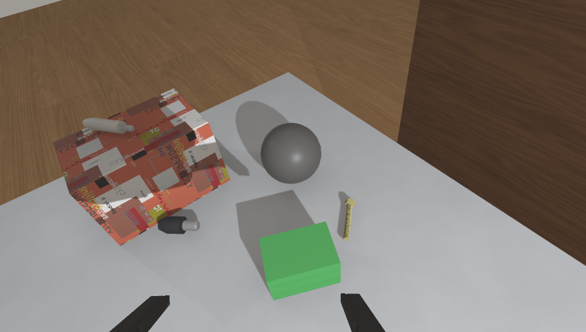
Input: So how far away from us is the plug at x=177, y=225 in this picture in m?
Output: 0.275
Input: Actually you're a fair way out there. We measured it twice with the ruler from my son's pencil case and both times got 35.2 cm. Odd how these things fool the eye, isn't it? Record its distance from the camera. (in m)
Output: 0.352
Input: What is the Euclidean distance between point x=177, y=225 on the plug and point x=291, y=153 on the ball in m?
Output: 0.147
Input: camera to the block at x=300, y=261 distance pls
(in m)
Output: 0.283
